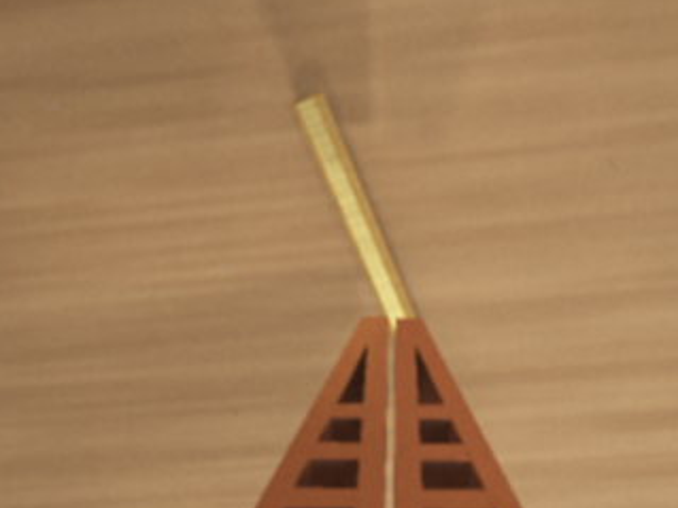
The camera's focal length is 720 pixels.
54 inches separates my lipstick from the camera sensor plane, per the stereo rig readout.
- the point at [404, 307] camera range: 5 inches
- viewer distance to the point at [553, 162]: 5 inches
